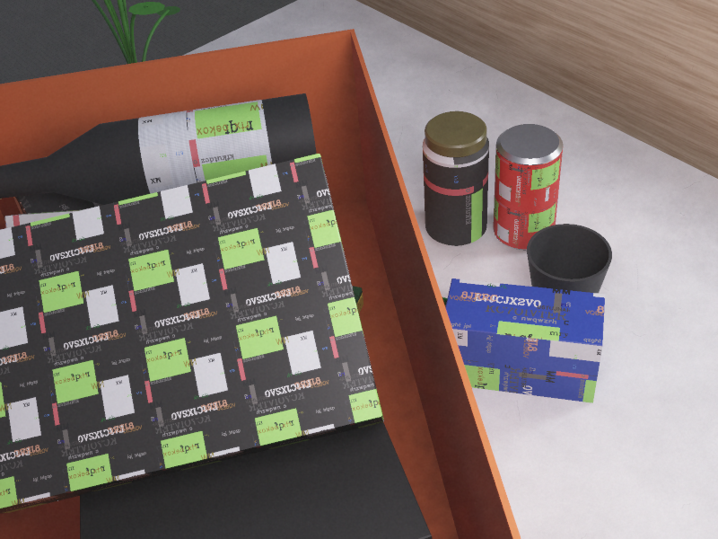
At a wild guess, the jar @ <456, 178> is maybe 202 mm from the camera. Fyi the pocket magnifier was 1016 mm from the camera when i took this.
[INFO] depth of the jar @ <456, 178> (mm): 918
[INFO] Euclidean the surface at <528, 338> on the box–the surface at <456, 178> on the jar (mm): 205
